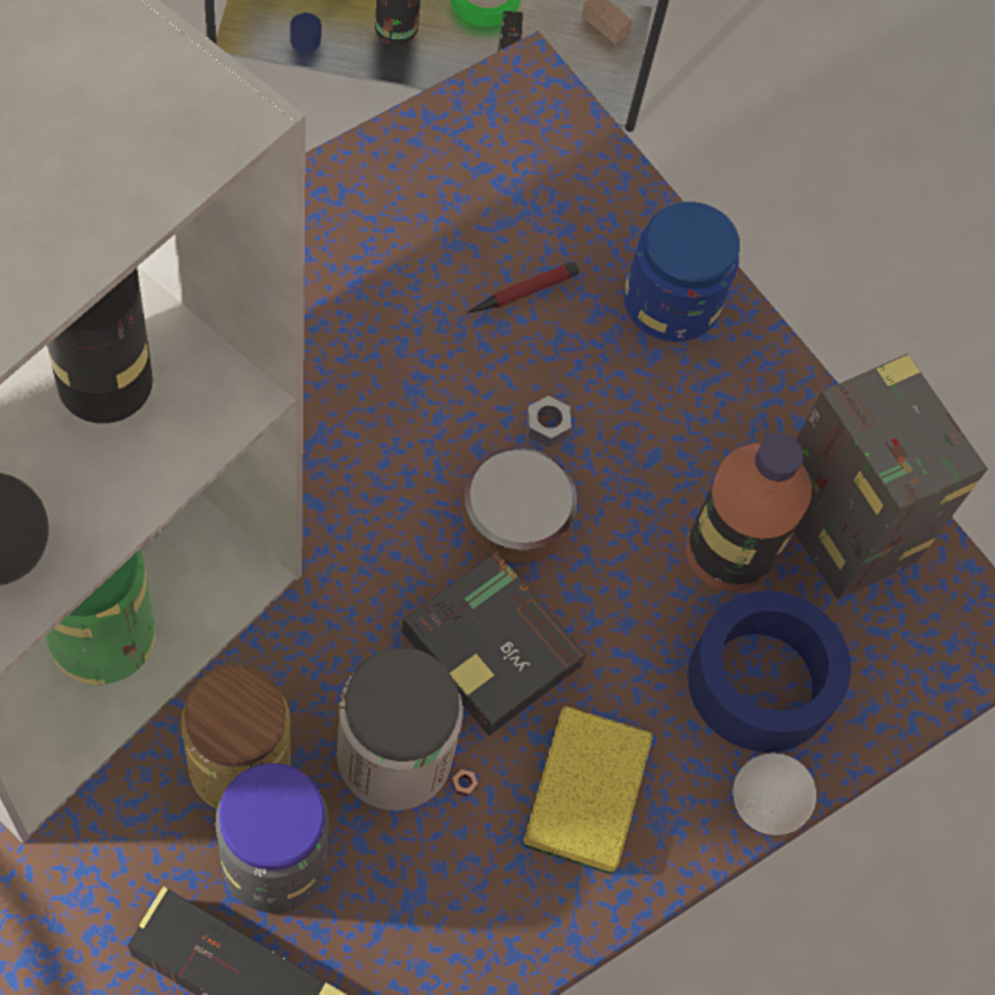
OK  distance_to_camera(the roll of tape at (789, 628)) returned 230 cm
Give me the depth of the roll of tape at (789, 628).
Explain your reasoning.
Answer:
Distance from the camera ~ 230.0 cm, as given
So the depth is 230.0 cm.
